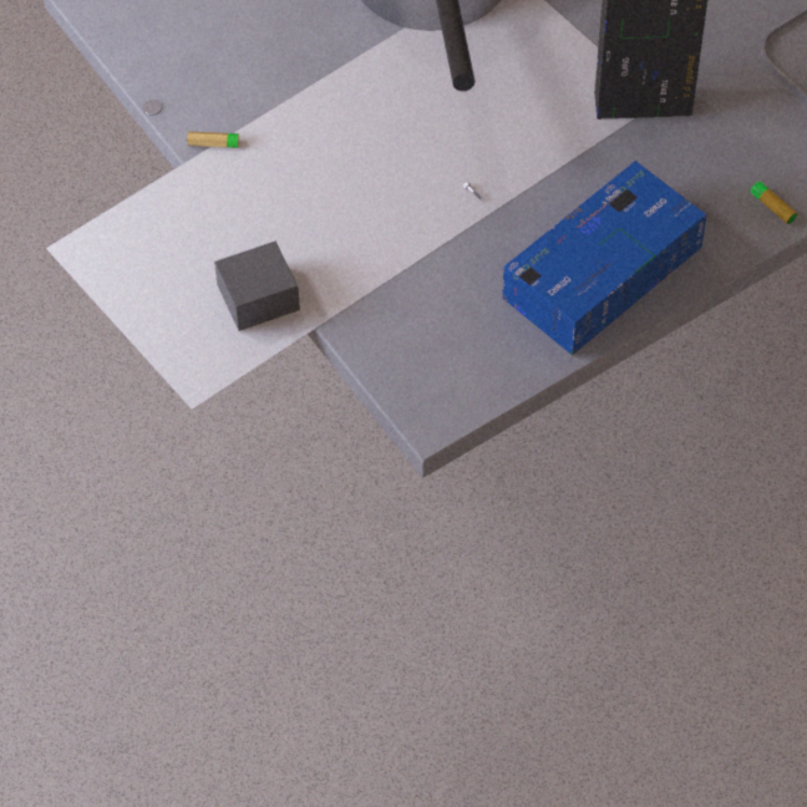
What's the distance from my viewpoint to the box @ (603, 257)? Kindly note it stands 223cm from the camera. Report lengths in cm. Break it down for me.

Distance from the camera = 223.0 cm (given)
Answer: 223.0 cm
